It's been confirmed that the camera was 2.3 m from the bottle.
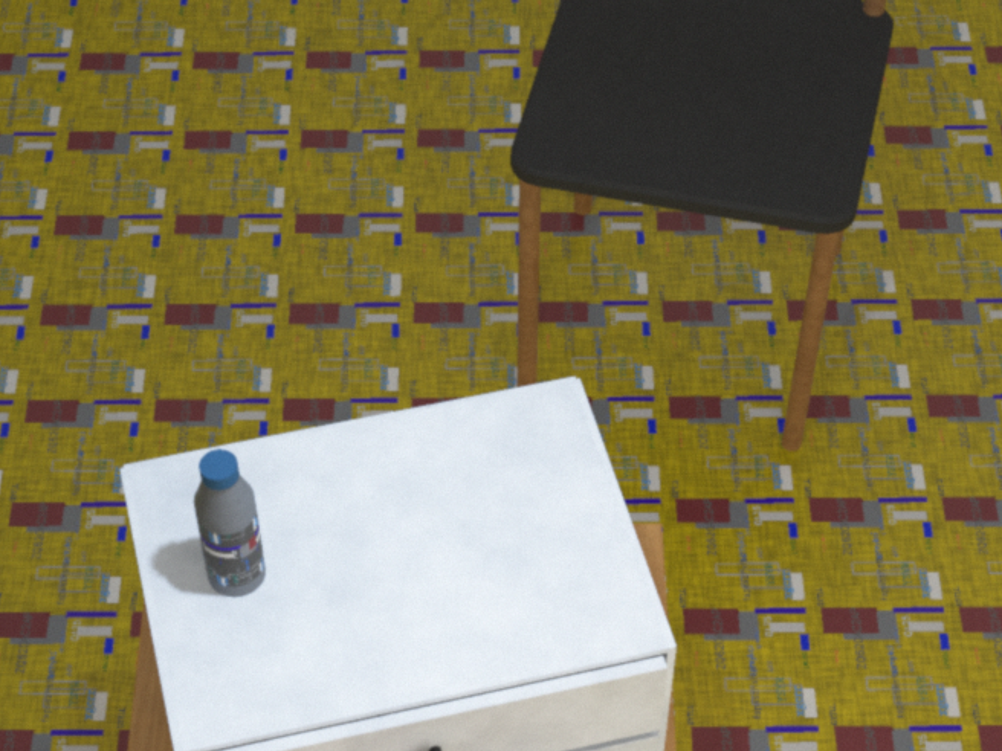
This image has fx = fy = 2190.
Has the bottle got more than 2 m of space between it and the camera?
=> Yes.
